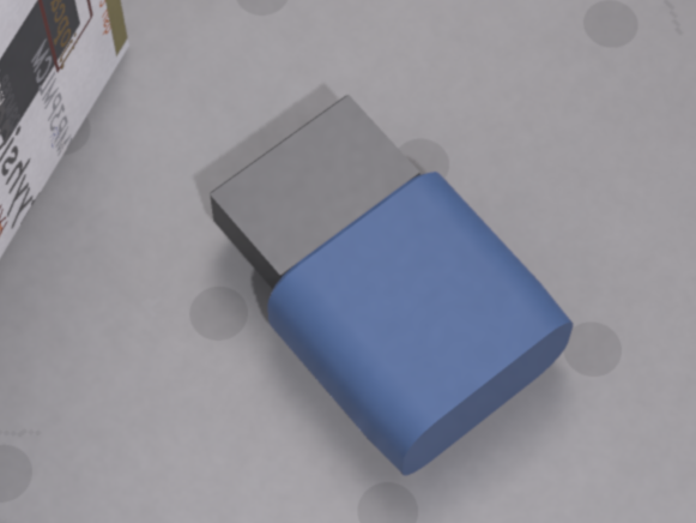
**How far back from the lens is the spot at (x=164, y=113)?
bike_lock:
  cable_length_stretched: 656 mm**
258 mm

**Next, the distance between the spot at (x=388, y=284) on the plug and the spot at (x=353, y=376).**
12 mm

